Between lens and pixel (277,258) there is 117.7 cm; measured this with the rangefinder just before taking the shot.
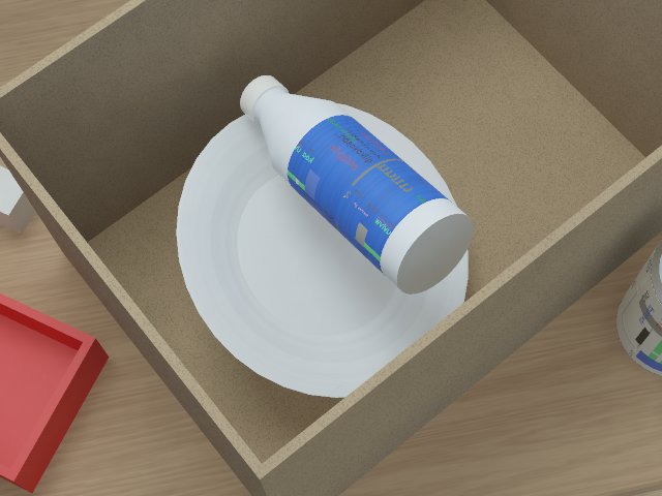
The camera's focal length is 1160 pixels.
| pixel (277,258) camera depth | 117.7 cm |
